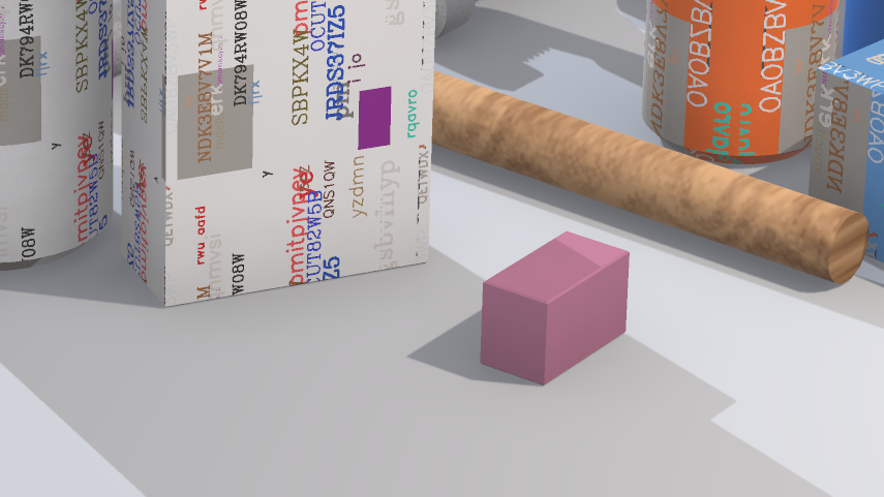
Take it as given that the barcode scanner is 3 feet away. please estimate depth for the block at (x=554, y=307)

5 feet

